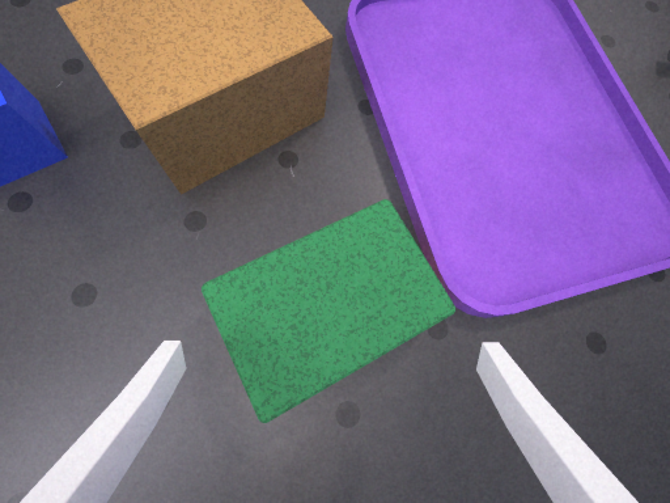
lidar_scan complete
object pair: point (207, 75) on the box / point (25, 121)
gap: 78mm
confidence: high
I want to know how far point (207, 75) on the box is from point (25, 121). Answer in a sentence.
You said it's 78mm.
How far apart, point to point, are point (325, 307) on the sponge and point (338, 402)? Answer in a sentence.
It comes to 45mm.
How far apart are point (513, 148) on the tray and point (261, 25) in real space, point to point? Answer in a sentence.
I get 138mm.
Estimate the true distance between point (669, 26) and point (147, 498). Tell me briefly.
Straight line: 390mm.
